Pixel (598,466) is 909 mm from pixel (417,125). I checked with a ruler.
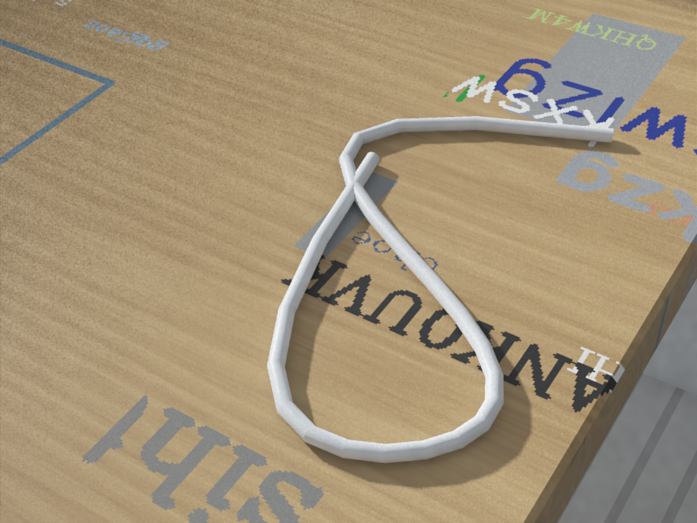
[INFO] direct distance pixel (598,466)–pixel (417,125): 909 mm.
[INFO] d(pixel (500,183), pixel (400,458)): 116 mm.
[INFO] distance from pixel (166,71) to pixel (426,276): 152 mm.
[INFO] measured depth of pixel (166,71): 390 mm.
